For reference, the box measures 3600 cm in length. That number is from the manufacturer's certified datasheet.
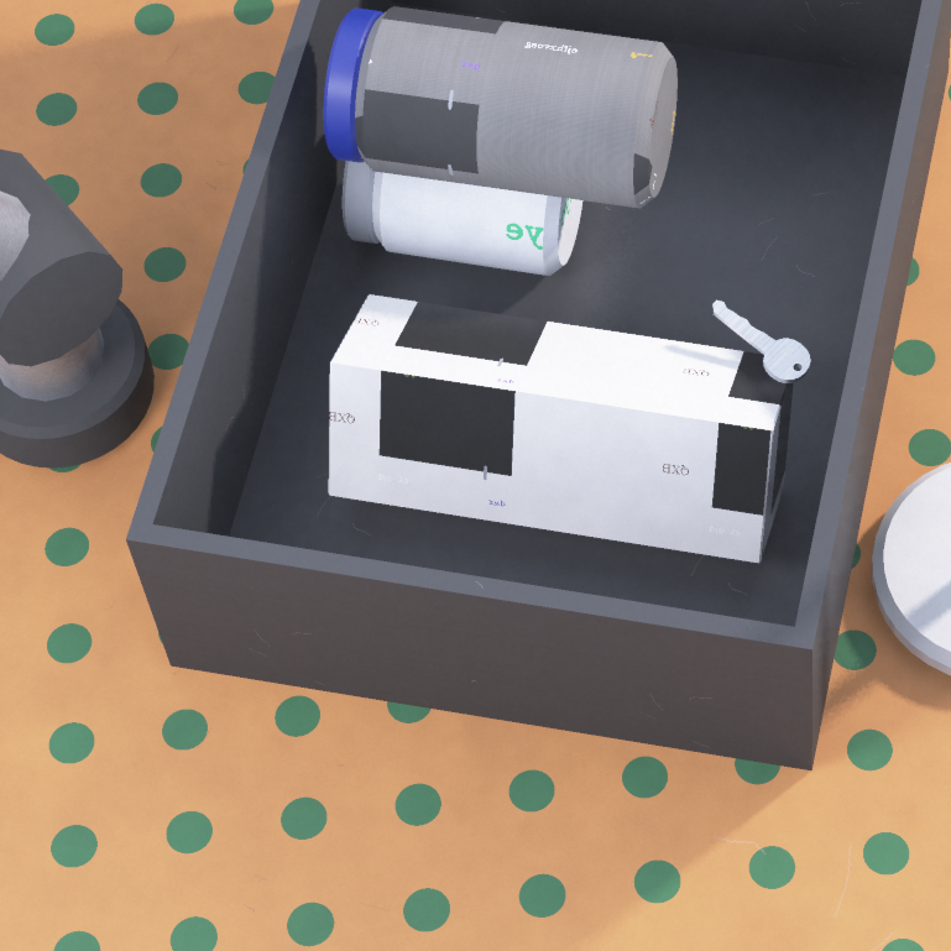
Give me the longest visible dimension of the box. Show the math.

3600 cm can't be right, so I'll go by the picture.
Distance from the camera ≈ 153.0 cm
Endpoints: (331, 392), (785, 462)
Apparent size = sqrt((785 - 331)^2 + (462 - 392)^2) = 459 px
Focal length ≈ 3360 px
Real size = distance from the camera * apparent size / focal length = 153.0 * 459 / 3360 = 20.9 cm
